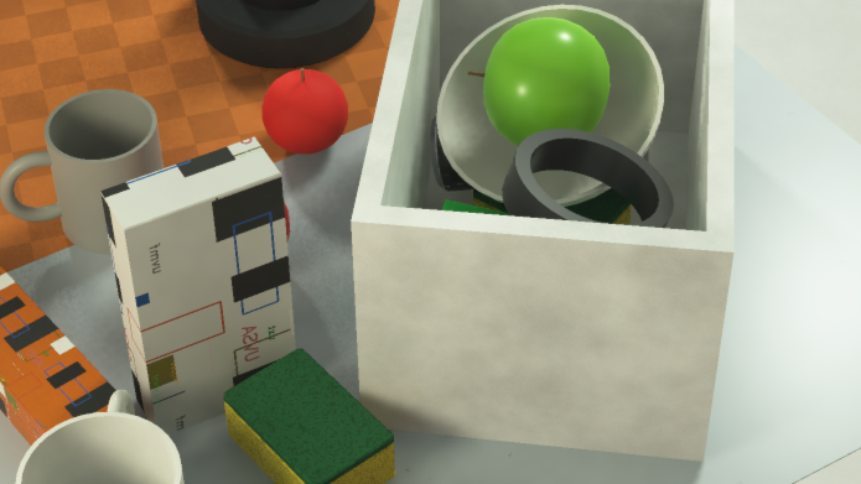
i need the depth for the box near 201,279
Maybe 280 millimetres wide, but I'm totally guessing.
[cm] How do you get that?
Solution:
Actual span ≈ 9.8 cm
Endpoints: (120, 302), (289, 272)
Span in the image = √((289 - 120)² + (302 - 272)²) = 172 px
Focal length ≈ 1830 px
Distance = focal length · actual span / span in the image = 1830 · 9.8 / 172 = 104.3 cm
